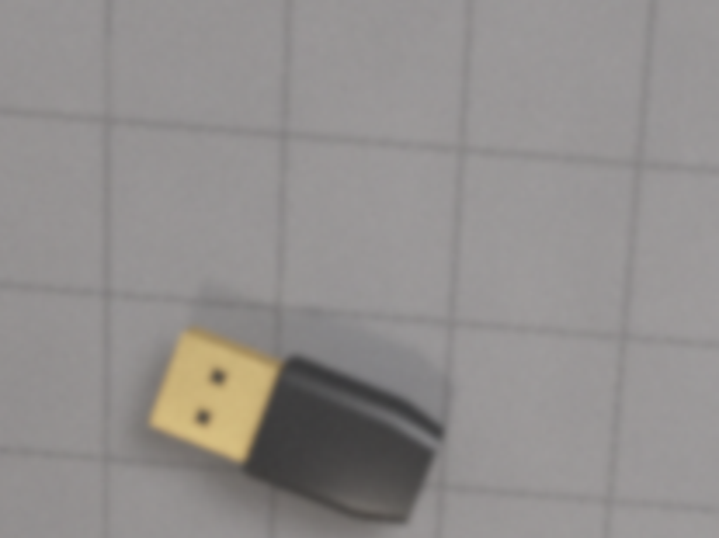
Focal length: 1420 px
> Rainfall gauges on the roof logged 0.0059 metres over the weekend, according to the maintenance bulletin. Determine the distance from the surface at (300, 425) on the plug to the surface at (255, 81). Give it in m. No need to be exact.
0.04 metres.
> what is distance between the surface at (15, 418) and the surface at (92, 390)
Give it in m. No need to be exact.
0.01 metres.
